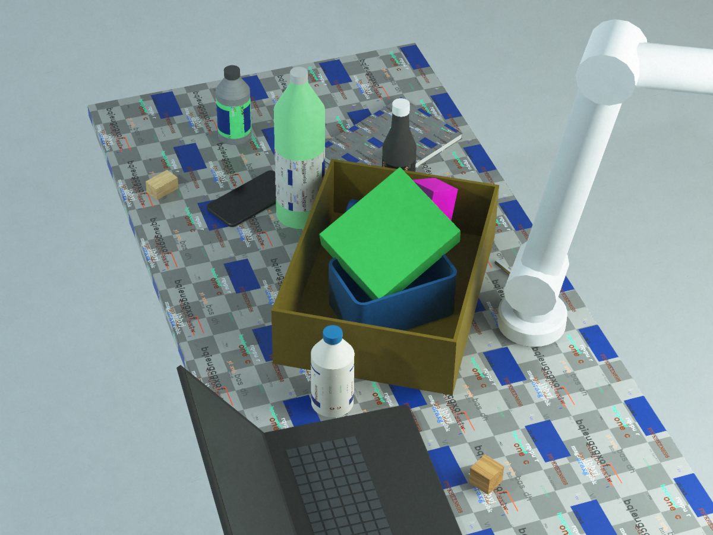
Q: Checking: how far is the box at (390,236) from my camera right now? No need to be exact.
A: 9 feet
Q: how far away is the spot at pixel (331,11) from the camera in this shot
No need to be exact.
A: 16 feet
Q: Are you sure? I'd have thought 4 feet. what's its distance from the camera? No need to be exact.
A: 16 feet
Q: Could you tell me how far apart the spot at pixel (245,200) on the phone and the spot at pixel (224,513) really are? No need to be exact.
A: 3 feet
